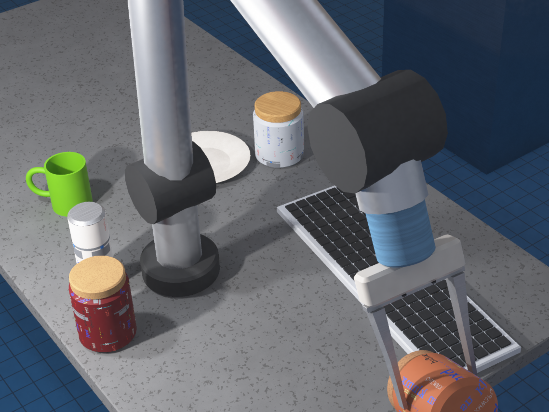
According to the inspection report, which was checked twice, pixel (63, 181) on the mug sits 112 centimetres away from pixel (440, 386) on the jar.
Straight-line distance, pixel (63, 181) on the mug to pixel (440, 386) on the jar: 112 centimetres.
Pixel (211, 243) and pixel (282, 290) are 18 centimetres apart.
